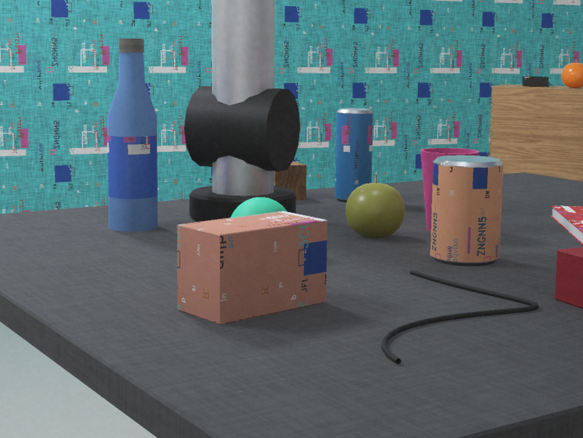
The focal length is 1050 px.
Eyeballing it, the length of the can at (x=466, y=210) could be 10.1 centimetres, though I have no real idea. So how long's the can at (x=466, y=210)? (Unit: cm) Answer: 11.5 centimetres.
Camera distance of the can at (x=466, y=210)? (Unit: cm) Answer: 109.3 centimetres.
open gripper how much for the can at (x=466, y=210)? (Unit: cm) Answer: 7.2 centimetres.
